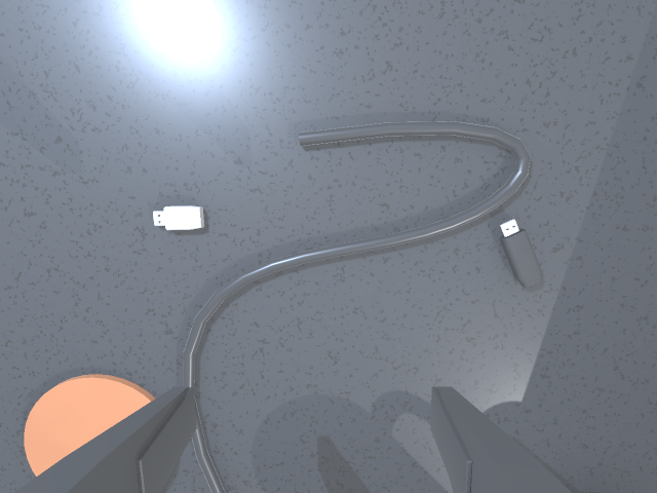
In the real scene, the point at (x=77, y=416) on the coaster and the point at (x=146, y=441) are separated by 16.3 centimeters, point to point.
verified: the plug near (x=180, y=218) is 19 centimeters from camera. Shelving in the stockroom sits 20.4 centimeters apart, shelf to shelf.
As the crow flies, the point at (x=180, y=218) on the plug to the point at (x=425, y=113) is 14 centimeters.
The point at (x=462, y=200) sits 19.3 centimeters from the camera.
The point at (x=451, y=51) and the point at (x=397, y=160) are 6 centimeters apart.
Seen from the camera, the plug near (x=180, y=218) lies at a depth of 19 centimeters.
